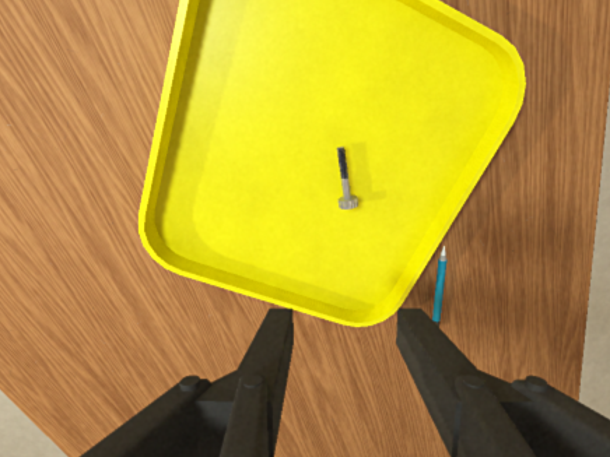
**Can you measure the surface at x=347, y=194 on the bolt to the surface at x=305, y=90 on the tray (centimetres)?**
9.7 cm

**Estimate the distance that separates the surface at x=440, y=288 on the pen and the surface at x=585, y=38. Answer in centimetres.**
25.6 cm

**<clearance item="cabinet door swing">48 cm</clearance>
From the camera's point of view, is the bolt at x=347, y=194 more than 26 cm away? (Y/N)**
Y

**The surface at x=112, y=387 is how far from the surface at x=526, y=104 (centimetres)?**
56.2 cm

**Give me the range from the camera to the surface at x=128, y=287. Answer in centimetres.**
36.7 cm

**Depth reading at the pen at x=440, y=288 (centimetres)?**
36 cm

